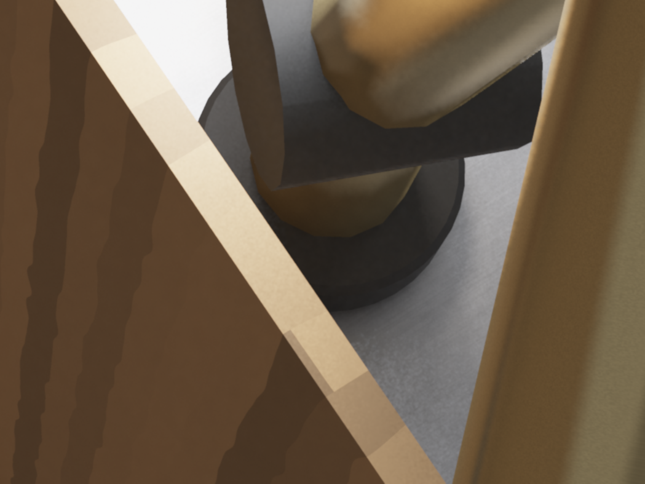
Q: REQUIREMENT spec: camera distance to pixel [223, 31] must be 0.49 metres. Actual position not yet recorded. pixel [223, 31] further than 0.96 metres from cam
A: Yes.
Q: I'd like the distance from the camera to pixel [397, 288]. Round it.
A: About 1.12 metres.
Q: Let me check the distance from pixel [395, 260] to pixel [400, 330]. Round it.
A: About 0.04 metres.
